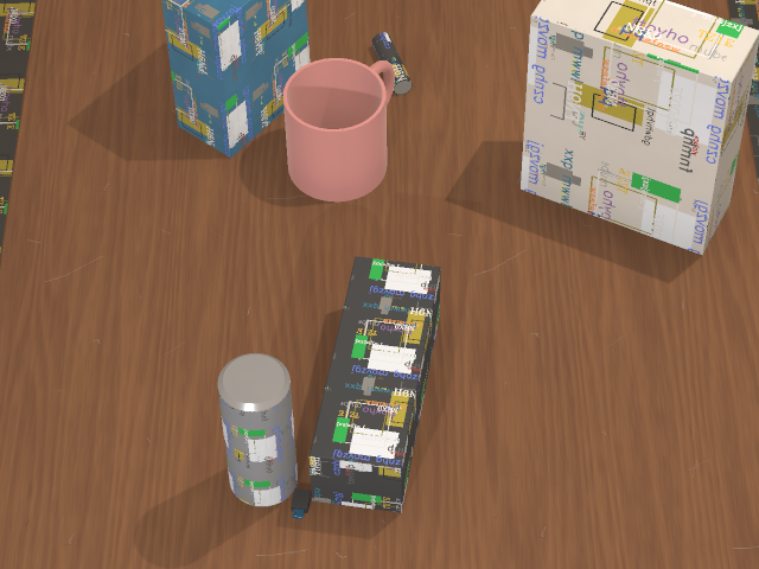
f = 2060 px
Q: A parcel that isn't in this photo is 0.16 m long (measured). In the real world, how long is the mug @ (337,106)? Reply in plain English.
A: My estimate is 0.12 m.
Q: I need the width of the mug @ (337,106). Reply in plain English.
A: Around 0.08 m, I'd say.
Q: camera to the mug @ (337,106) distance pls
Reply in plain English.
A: It's about 1.82 m away.
